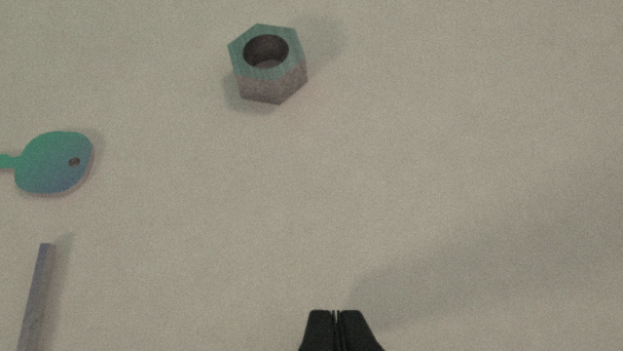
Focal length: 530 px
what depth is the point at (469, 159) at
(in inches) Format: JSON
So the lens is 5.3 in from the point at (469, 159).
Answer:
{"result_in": 5.3}
